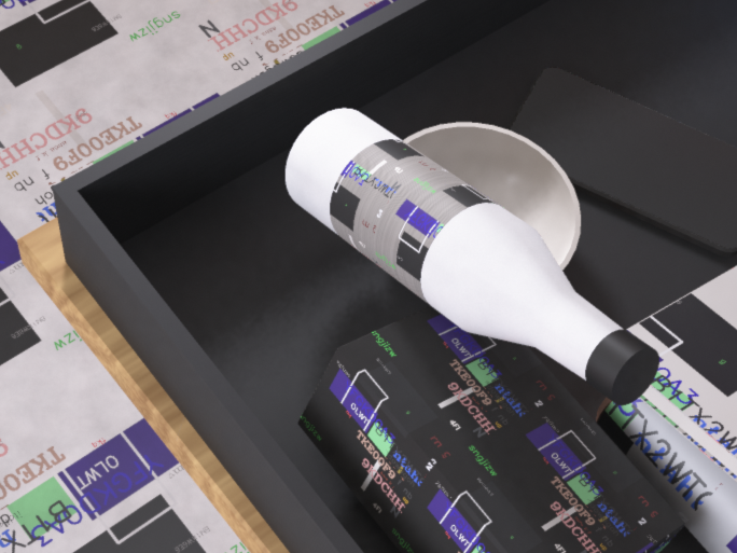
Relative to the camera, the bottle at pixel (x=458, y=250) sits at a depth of 70 cm.
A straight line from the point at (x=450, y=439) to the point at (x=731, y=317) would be 17 cm long.
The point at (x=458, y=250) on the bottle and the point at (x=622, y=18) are 32 cm apart.
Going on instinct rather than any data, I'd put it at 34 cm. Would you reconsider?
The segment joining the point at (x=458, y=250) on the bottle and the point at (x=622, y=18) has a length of 32 cm.
